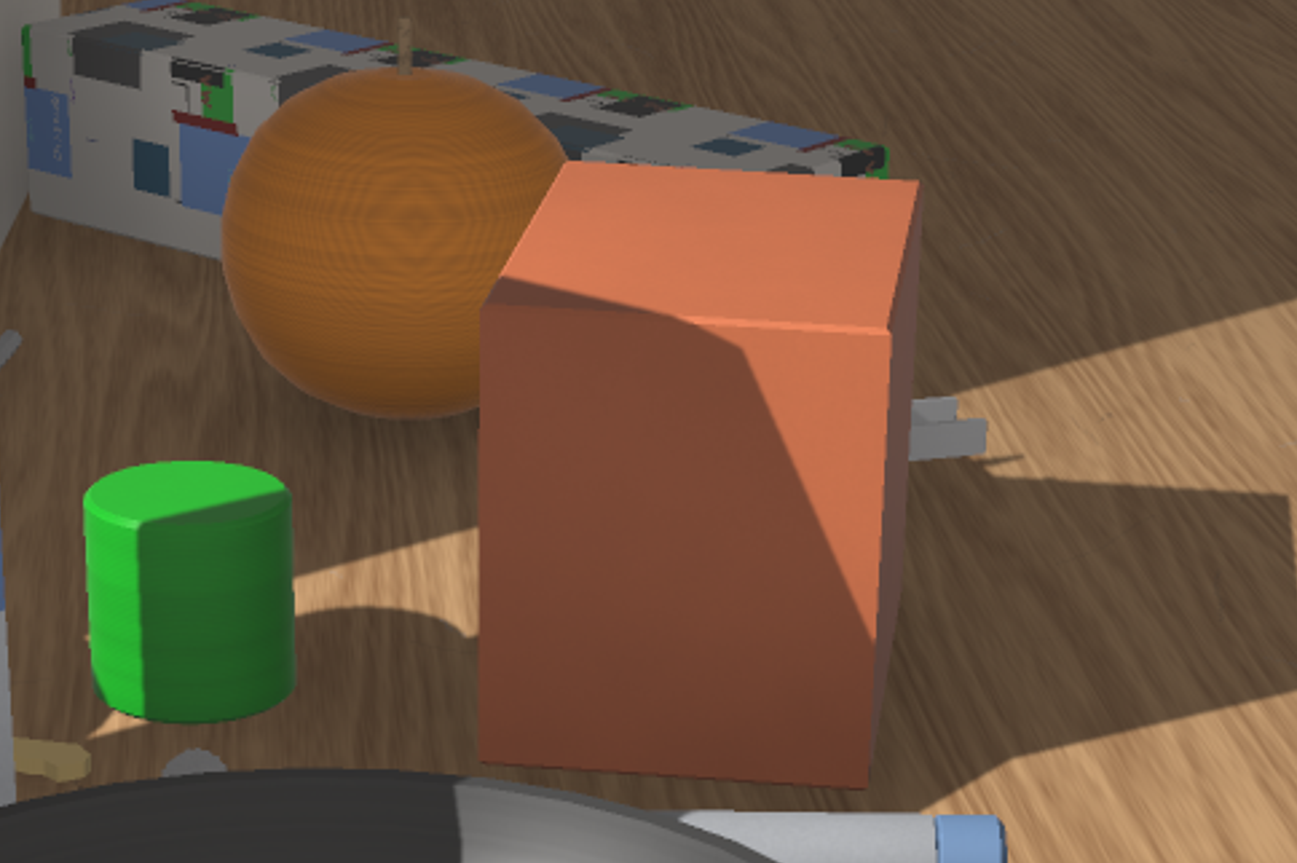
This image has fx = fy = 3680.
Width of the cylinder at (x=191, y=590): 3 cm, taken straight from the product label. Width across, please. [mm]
The answer is 30 mm.

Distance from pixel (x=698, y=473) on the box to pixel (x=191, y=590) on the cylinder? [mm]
It comes to 80 mm.

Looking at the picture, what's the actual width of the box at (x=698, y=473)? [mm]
62 mm wide.

